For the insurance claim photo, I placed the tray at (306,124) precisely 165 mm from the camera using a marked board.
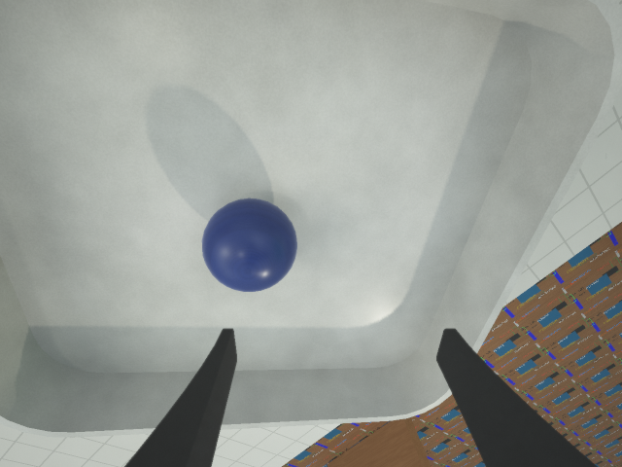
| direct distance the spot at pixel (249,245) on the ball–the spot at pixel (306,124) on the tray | 78 mm |
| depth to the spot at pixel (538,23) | 142 mm |
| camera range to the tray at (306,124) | 165 mm |
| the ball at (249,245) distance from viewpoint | 140 mm |
